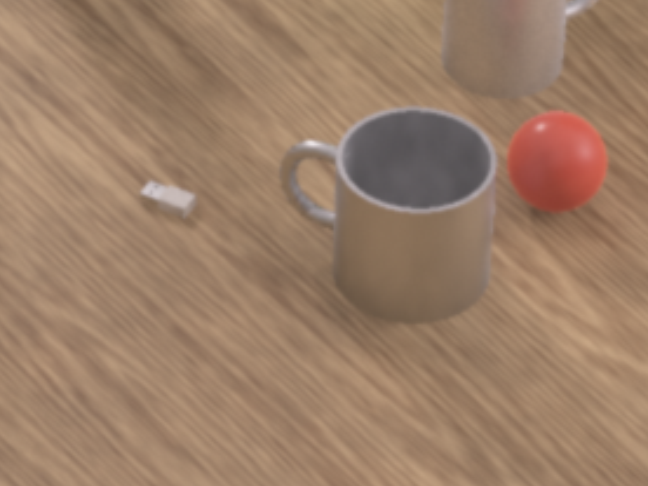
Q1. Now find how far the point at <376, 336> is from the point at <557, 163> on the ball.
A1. 0.15m

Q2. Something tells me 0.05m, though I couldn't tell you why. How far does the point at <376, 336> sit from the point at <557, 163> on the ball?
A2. 0.15m

